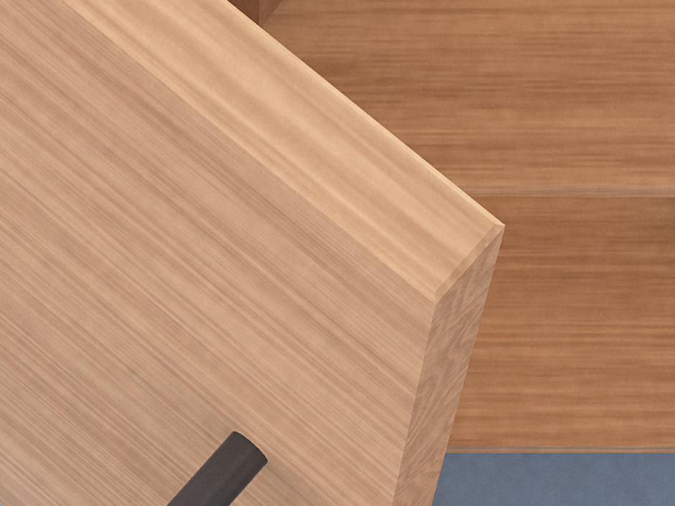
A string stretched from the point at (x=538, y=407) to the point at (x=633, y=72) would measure 20.3cm.
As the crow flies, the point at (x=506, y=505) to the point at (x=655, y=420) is 4.3cm.
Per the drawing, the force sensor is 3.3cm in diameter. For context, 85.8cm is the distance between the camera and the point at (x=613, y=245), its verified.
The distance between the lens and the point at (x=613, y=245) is 85.8cm.
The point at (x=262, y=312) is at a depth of 49.7cm.
